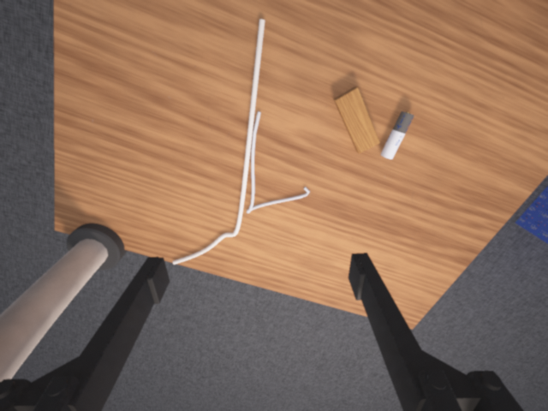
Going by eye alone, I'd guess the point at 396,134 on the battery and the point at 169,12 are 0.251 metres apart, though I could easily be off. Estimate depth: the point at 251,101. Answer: Around 0.371 metres.
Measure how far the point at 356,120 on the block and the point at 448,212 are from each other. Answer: Around 0.237 metres.
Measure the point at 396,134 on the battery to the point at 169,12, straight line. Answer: Around 0.334 metres.
